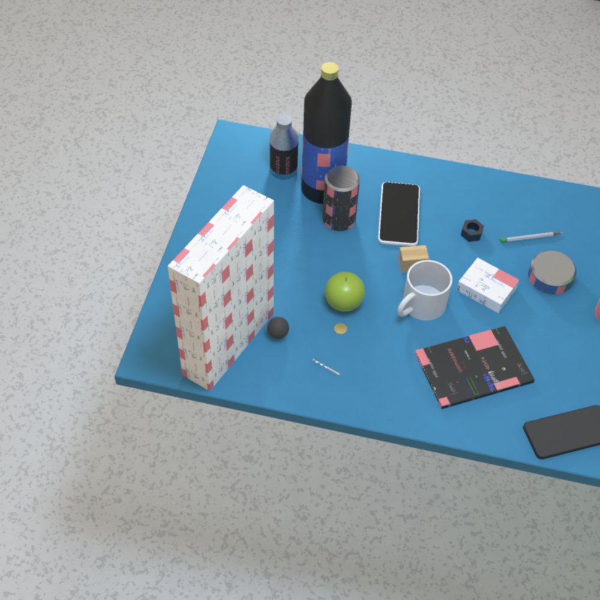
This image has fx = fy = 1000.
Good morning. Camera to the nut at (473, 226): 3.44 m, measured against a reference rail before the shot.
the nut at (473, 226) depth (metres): 3.44
